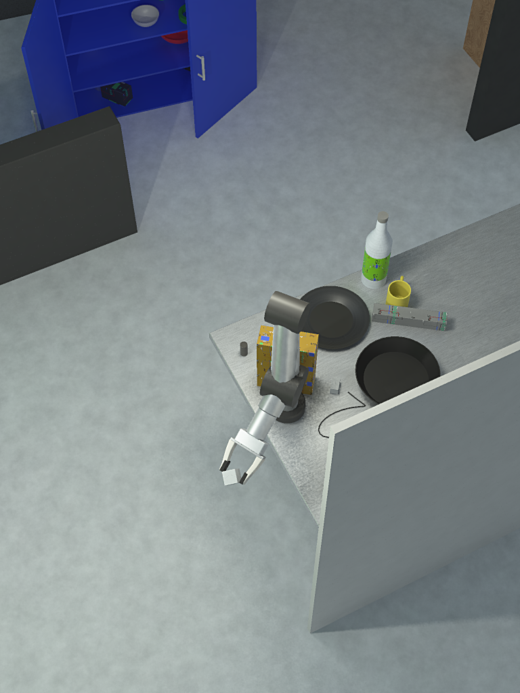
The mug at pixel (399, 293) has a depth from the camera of 10.4 feet.
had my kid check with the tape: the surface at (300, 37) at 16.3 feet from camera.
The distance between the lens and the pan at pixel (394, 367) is 10.1 feet.
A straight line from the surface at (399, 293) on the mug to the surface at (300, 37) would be 7.2 feet long.
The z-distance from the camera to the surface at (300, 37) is 16.3 feet.
